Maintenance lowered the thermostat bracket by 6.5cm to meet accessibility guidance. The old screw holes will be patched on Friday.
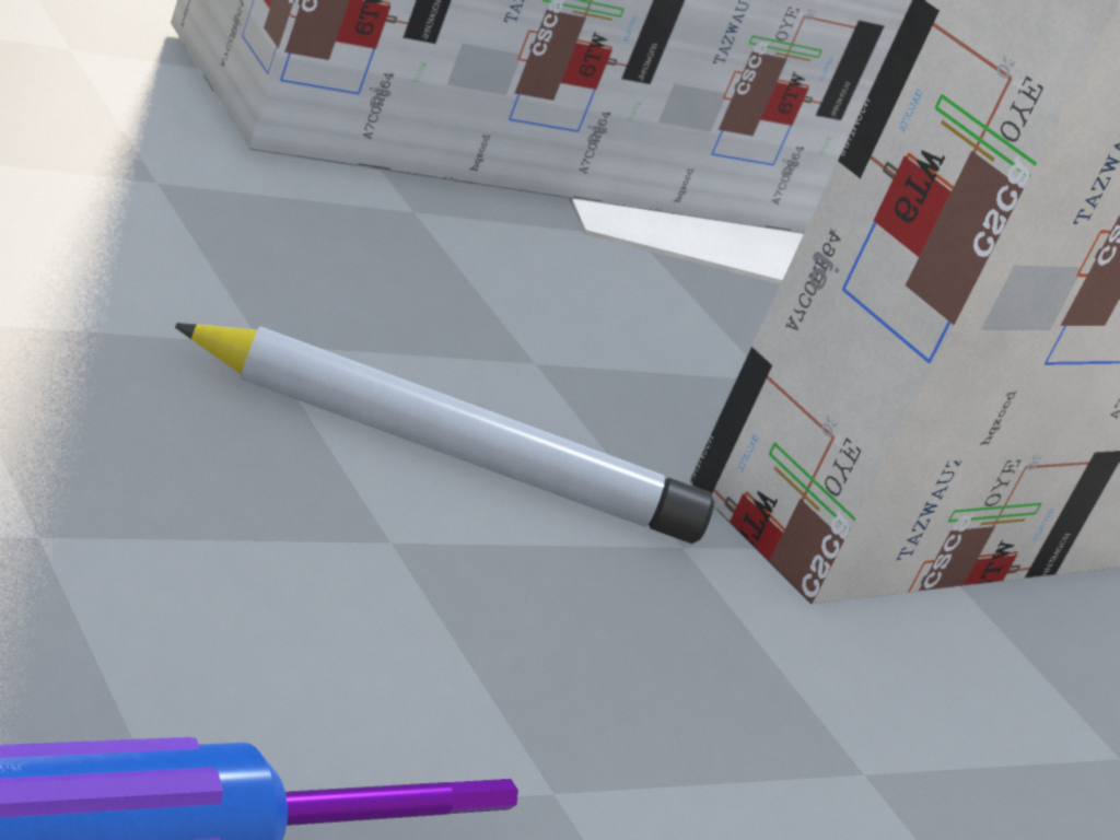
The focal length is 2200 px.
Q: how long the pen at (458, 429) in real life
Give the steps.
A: Distance from the camera: about 36.6 cm
Endpoints: (175, 325), (709, 521)
Apparent size = sqrt((709 - 175)^2 + (521 - 325)^2) = 569 px
Actual size = distance from the camera * apparent size / focal length = 36.6 * 569 / 2200 = 9.5 cm
